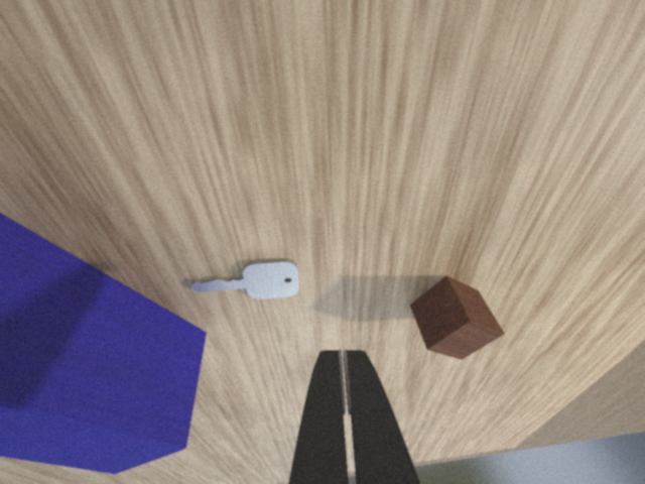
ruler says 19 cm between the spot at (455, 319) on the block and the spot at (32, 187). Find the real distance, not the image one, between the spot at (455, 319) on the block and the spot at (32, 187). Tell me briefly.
19 cm

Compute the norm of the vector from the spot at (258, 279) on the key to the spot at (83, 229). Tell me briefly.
Straight line: 7.6 cm.

